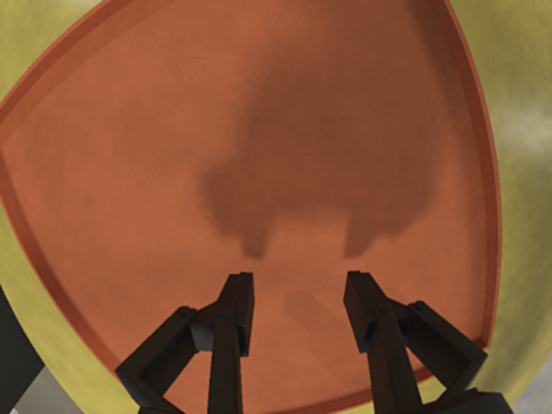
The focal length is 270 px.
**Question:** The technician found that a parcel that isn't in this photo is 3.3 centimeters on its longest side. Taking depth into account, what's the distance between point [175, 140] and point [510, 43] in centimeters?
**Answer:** 21.2

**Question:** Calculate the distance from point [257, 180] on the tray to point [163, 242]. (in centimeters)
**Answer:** 6.2

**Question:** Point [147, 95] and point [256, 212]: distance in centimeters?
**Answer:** 8.1

